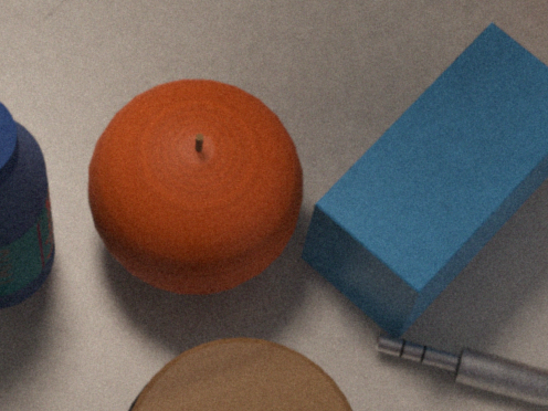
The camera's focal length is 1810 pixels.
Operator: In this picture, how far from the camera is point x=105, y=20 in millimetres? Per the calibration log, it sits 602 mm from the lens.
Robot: I'll go with the given 602 mm.
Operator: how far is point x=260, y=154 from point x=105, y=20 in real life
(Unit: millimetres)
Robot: I get 102 mm.
